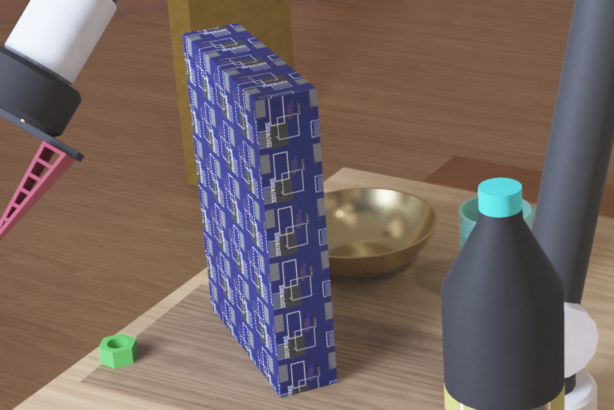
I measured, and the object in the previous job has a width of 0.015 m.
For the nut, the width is 0.036 m.
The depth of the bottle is 1.167 m.
